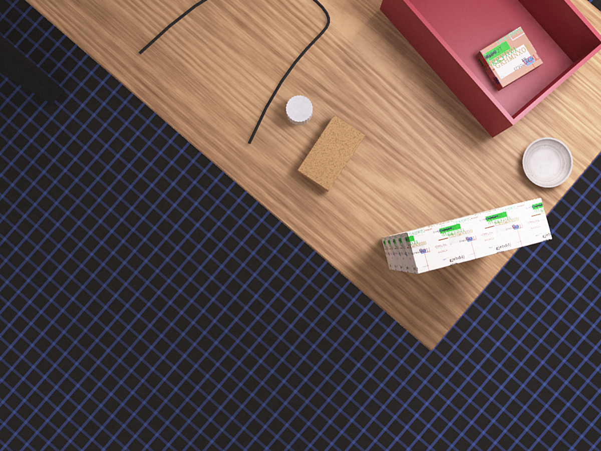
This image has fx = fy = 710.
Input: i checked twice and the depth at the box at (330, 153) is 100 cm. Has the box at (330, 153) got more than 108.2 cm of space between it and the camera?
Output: No.
